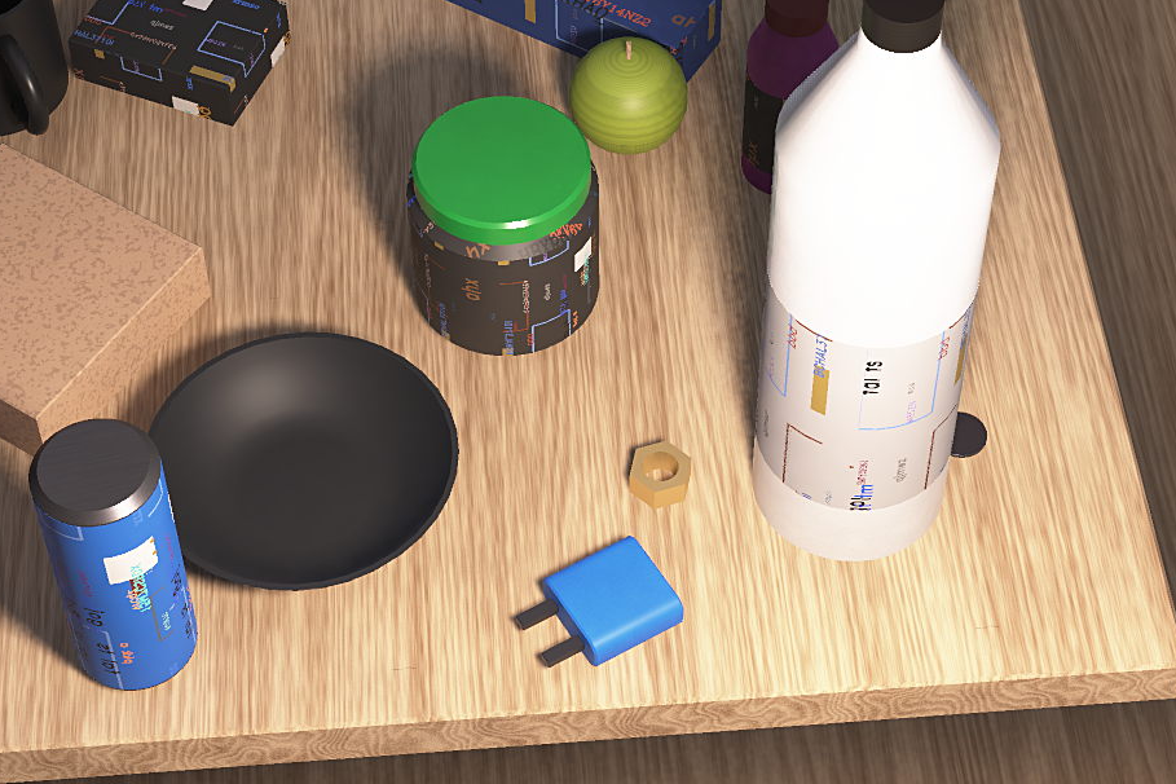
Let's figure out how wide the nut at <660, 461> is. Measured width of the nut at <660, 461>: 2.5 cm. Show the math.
Actual size = 2.5 cm (as stated)
No estimate is needed, so the answer is 2.5 cm.
